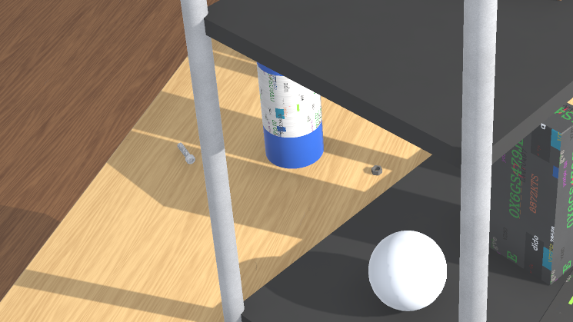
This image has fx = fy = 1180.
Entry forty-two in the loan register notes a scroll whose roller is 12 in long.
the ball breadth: 2.5 in.
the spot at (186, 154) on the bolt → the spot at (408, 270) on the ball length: 13 in.
